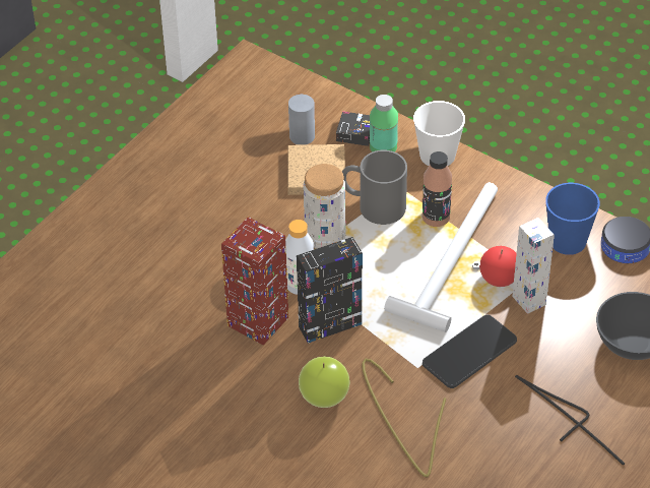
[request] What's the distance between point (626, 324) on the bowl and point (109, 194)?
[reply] ~0.93 meters.
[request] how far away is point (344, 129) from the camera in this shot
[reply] ~3.39 meters.
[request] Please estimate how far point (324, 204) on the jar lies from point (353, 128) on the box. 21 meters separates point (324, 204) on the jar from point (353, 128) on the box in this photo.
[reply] Roughly 0.3 meters. The 21 meters figure must have the wrong number or unit.
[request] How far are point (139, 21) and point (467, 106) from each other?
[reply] ~0.92 meters.
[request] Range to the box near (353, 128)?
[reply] ~3.39 meters.
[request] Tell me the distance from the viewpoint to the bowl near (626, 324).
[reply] ~3.1 meters.
